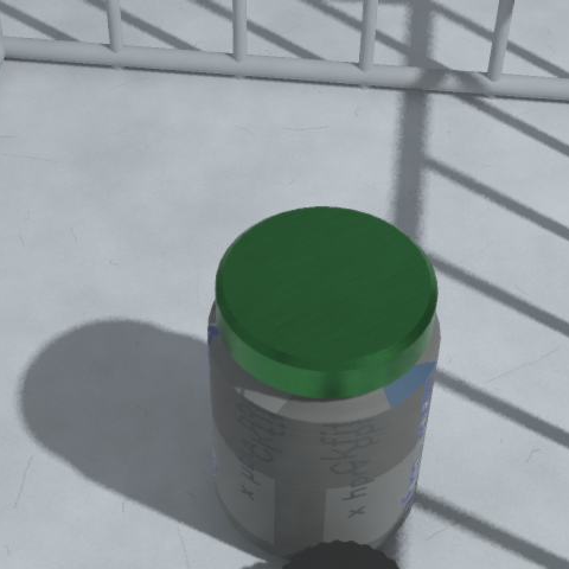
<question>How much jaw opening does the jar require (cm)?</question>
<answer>6.2cm</answer>
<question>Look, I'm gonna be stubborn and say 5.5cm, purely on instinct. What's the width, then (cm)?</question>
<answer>6.2cm</answer>
